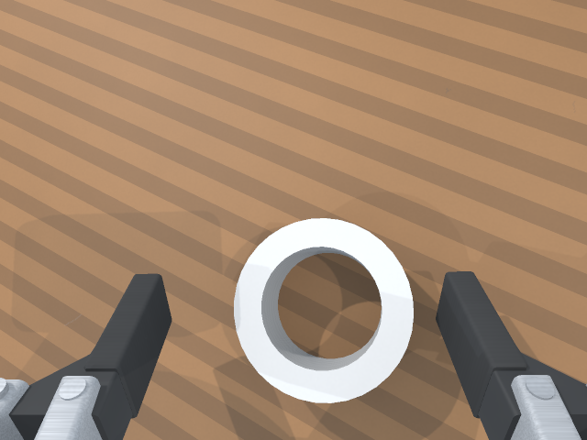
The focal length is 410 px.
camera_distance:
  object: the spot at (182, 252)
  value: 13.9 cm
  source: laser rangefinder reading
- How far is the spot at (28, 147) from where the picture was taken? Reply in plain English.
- The camera is 15.9 cm from the spot at (28, 147).
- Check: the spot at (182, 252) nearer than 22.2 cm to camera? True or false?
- True
